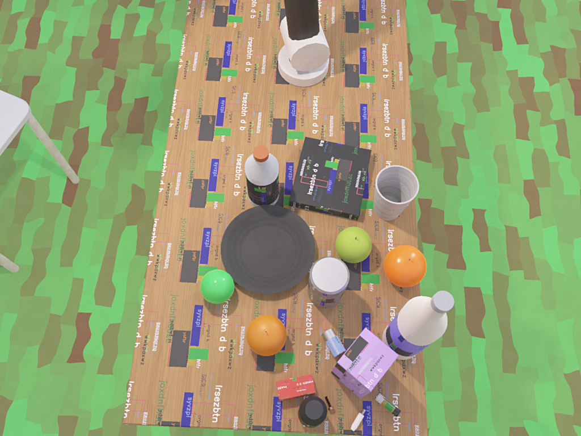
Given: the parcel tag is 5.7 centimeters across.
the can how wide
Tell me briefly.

6.9 centimeters, roughly.

